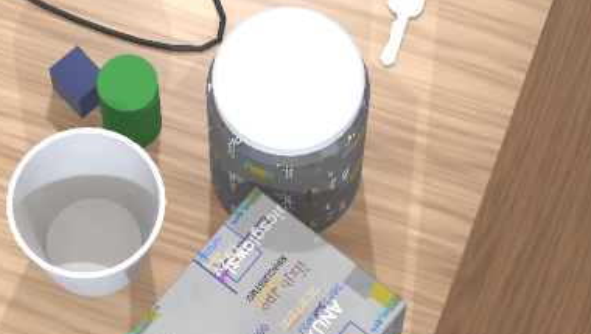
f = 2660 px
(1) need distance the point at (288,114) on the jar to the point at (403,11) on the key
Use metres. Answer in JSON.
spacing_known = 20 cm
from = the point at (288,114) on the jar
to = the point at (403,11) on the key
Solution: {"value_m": 0.2}
